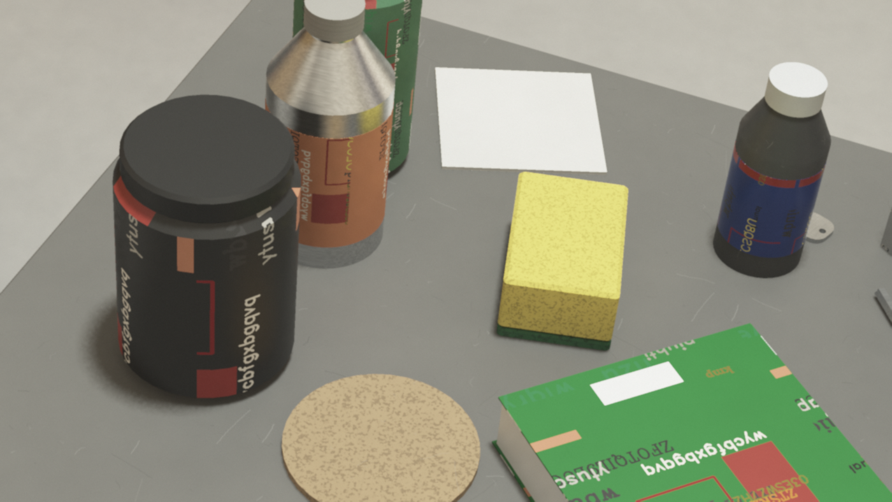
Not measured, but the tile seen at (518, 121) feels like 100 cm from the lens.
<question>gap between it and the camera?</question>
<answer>116.2 cm</answer>
